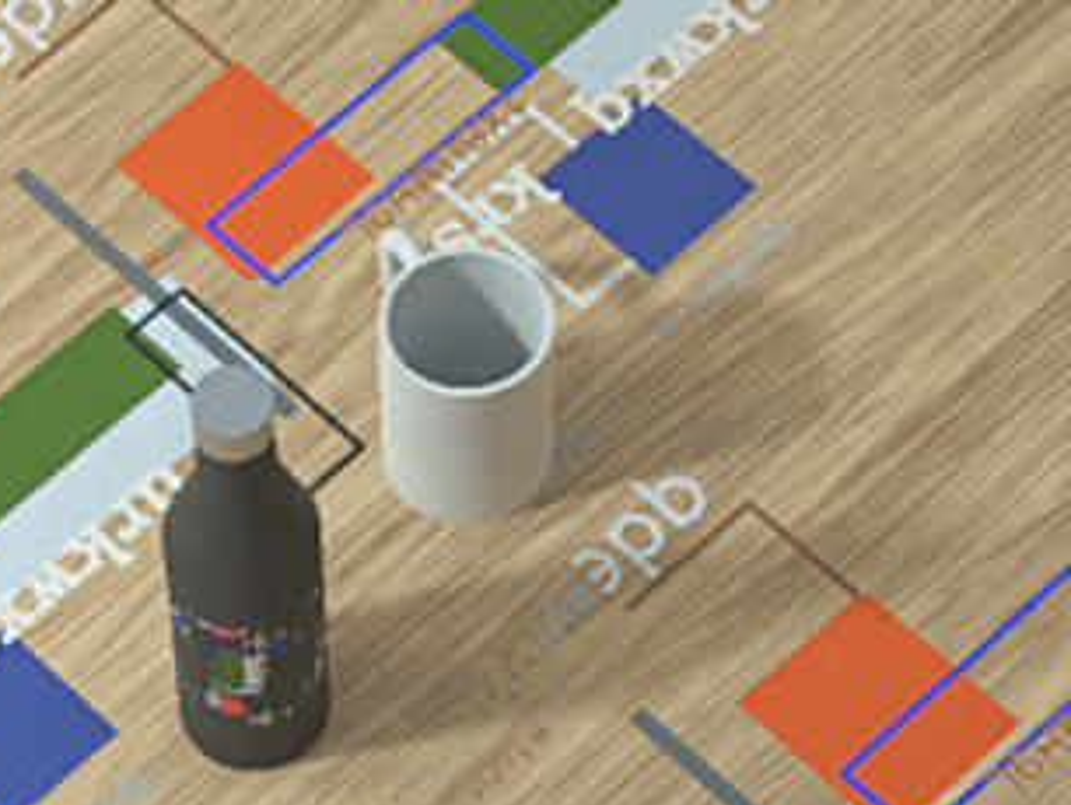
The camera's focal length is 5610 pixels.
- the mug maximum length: 0.4 ft.
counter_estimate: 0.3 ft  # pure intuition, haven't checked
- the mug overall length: 0.4 ft.
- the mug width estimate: 0.2 ft.
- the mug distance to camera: 7.4 ft.
